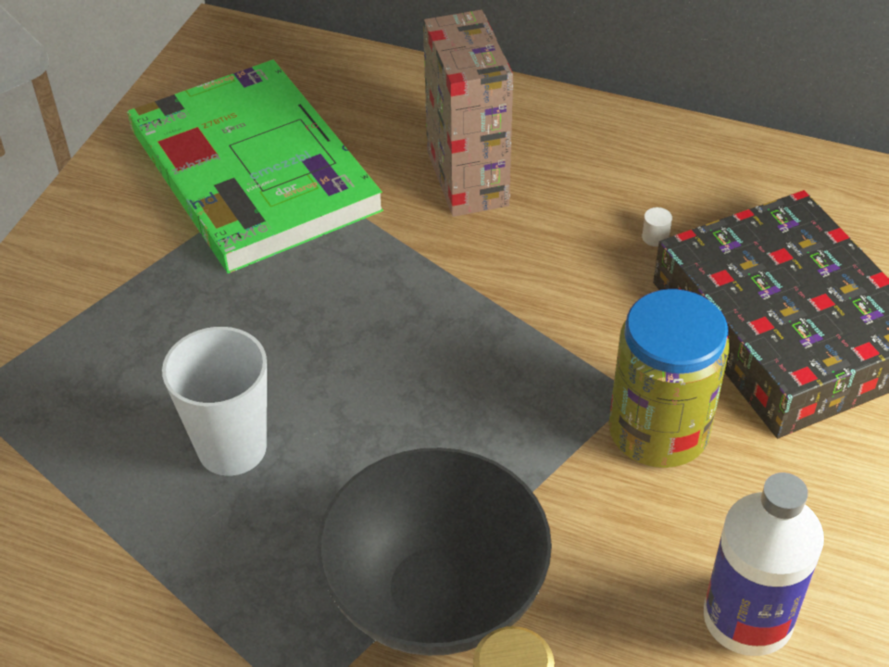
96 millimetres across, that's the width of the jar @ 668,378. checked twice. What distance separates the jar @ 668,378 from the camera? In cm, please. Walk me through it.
Actual size: about 9.6 cm (given)
Edges: (614, 369), (720, 387)
Apparent size = sqrt((720 - 614)^2 + (387 - 369)^2) = 108 px
Focal length: about 1370 px
Depth = focal length * actual size / apparent size = 1370 * 9.6 / 108 = 121.8 cm
